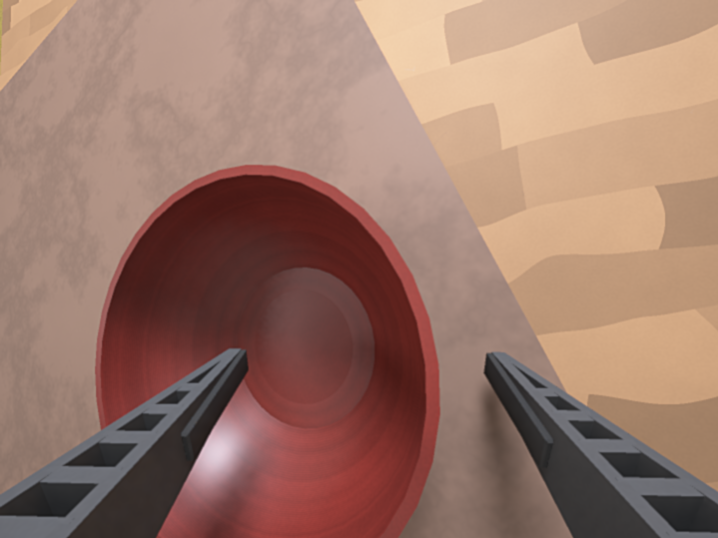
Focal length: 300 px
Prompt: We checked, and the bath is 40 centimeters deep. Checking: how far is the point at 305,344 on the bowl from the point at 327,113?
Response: 10.2 centimeters

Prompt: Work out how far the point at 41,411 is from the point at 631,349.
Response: 31 centimeters

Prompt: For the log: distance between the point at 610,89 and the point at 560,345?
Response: 8.5 centimeters

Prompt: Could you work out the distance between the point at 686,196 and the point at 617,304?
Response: 3.7 centimeters

